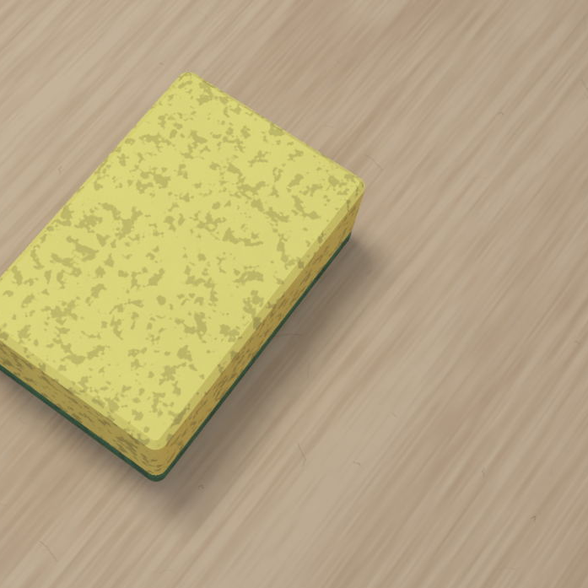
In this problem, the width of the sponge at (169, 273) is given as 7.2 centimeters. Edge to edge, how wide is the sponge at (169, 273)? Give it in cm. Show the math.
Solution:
Real size ≈ 7.2 cm (from the question)
There's nothing to calculate: the width is 7.2 cm.
